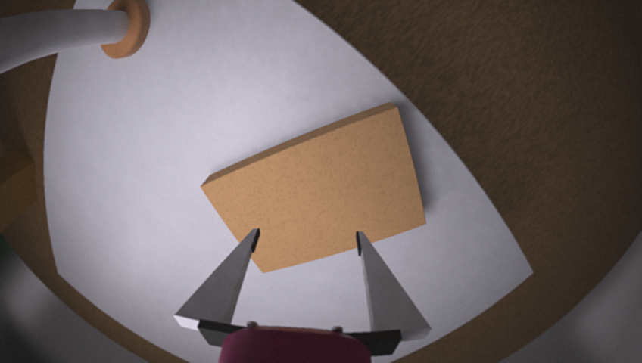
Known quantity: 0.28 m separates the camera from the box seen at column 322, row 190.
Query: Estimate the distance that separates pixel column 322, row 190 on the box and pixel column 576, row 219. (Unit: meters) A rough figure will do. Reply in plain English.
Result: As the crow flies, pixel column 322, row 190 on the box to pixel column 576, row 219 is 2.01 m.
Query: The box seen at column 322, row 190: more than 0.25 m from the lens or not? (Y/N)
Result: Y
